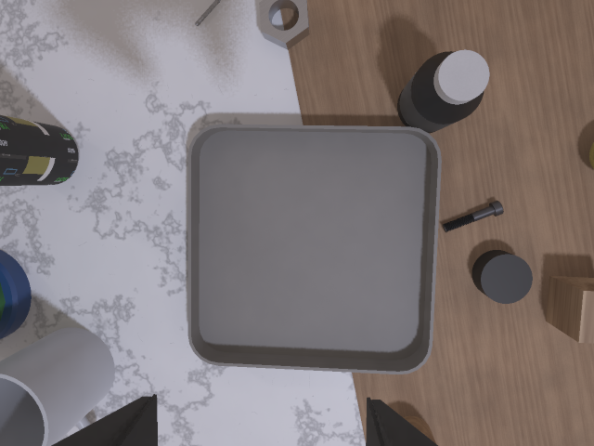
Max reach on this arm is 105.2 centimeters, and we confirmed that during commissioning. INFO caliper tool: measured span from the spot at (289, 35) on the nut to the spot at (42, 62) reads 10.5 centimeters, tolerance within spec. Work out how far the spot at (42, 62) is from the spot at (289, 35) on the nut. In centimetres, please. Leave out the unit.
10.5
